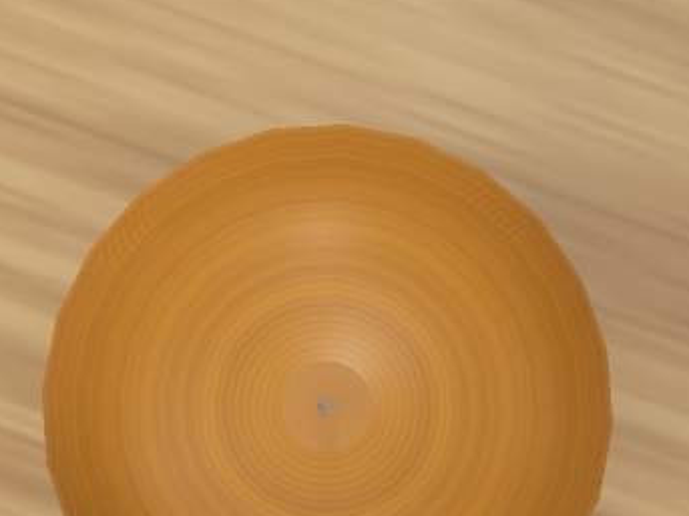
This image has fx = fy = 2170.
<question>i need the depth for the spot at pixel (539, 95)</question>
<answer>That's 35cm.</answer>
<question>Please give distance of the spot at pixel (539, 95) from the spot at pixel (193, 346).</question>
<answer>9.7cm</answer>
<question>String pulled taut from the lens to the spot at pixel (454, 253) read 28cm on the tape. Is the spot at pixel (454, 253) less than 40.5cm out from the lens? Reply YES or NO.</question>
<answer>YES</answer>
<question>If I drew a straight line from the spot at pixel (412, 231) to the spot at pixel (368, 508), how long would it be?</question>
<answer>3.6cm</answer>
